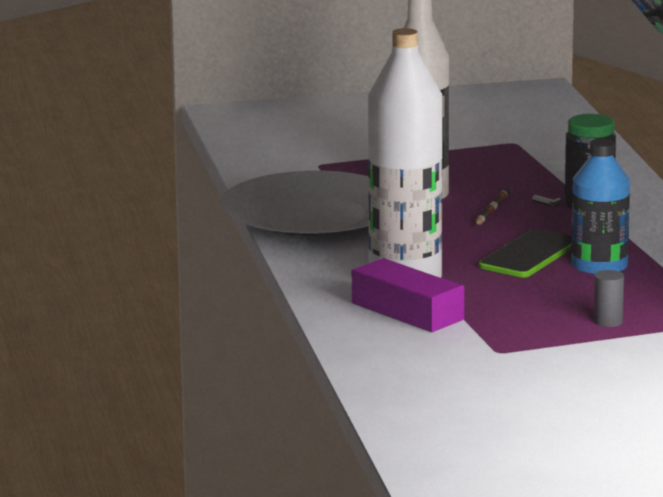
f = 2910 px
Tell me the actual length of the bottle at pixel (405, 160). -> Along its longest axis, the bottle at pixel (405, 160) measures 0.28 metres.
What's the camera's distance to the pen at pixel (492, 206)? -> The z-distance from the camera to the pen at pixel (492, 206) is 3.74 metres.
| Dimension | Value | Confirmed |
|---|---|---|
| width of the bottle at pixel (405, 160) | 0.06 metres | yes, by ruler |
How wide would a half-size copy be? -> That comes to 0.03 metres.
